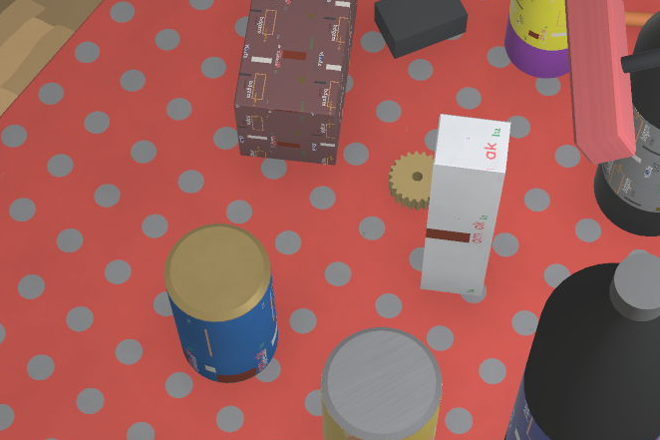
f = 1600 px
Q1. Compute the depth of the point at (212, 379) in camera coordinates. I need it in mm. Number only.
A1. 1084

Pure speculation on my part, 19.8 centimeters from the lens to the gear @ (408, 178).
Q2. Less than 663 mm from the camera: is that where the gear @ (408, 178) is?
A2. Nope

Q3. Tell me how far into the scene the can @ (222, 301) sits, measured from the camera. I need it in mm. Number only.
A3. 983

